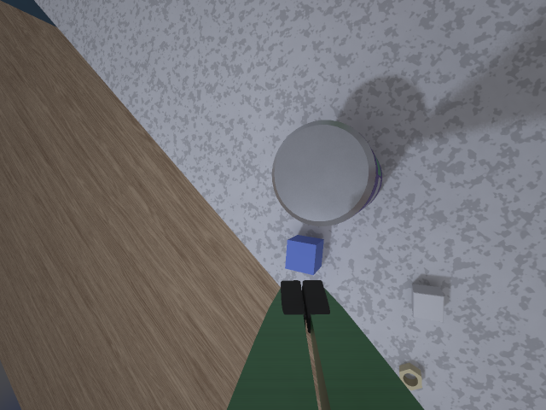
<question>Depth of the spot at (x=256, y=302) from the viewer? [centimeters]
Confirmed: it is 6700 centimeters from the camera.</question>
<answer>That 6700 centimeters doesn't fit this picture. I'd estimate 144.6 centimeters.</answer>
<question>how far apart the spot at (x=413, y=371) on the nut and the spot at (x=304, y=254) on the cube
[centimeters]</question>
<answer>15.3 centimeters</answer>
